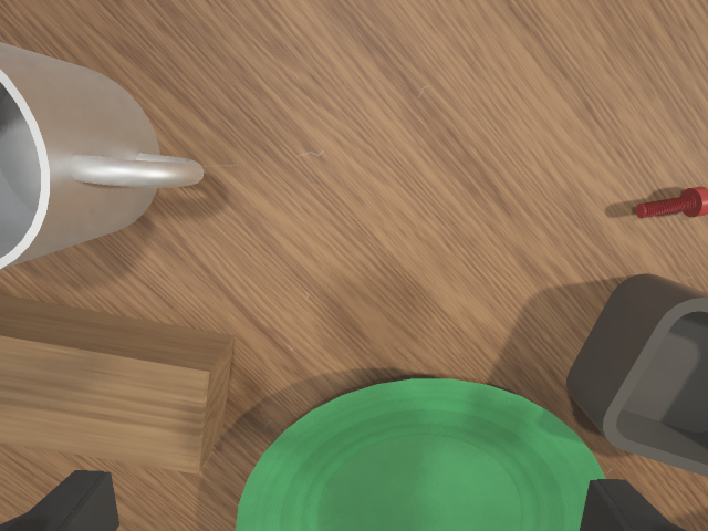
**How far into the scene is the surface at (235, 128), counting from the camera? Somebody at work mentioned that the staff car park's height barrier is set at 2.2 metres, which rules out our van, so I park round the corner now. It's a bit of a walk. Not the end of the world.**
Roughly 0.21 metres

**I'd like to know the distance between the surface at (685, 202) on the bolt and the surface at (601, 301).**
Roughly 0.06 metres

